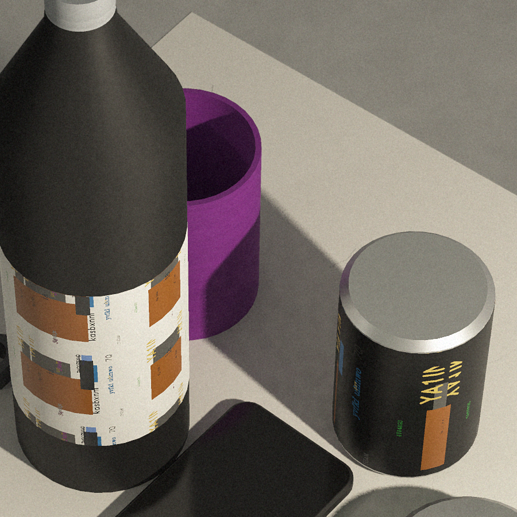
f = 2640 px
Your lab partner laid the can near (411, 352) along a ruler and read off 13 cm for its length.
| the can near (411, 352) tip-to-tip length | 13 cm. |
